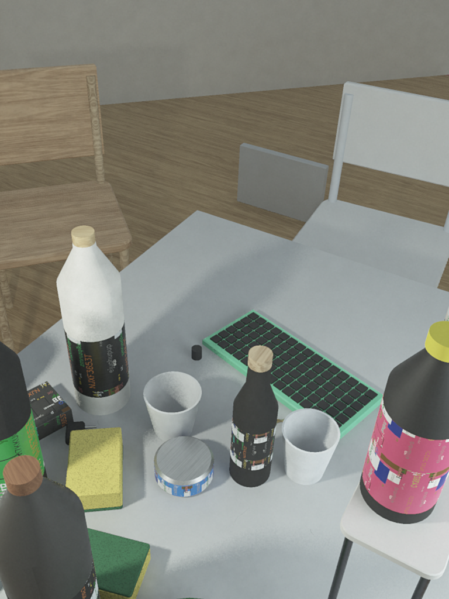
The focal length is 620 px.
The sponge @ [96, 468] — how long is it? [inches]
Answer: 4.6 inches
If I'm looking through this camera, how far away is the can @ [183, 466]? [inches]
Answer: 34 inches
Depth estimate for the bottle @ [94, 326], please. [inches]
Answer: 34 inches
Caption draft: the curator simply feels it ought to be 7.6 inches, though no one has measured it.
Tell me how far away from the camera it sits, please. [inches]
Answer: 34 inches
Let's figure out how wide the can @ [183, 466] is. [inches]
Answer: 3.2 inches
